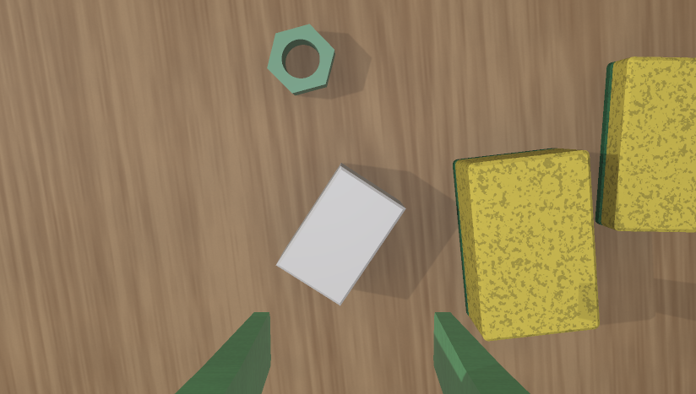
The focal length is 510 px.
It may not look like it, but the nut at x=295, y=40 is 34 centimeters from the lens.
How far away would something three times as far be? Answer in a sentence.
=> That would be 102 centimeters.
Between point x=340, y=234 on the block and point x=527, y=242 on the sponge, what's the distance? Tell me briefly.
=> Straight line: 12 centimeters.
